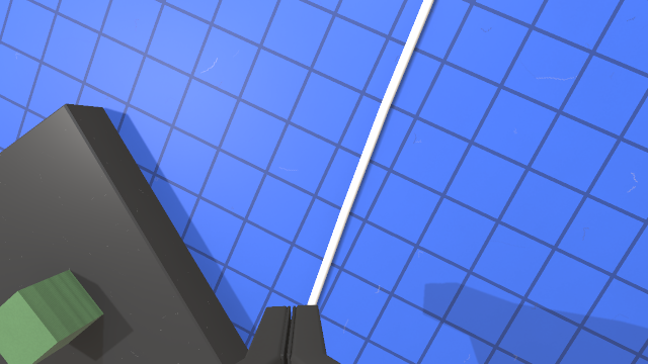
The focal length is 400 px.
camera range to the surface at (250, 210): 18.4 centimetres
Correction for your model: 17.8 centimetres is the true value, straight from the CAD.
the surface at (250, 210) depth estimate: 17.8 centimetres
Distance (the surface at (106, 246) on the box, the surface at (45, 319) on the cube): 3.3 centimetres
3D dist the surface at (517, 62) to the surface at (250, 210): 12.5 centimetres
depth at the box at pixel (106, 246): 16.6 centimetres
